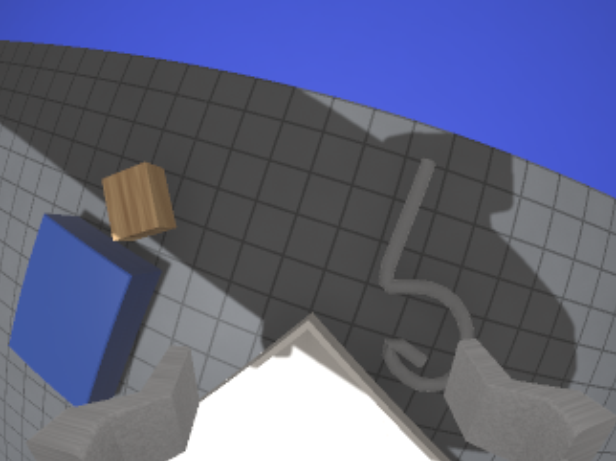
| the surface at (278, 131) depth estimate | 17.3 cm |
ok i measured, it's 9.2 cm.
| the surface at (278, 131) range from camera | 9.2 cm |
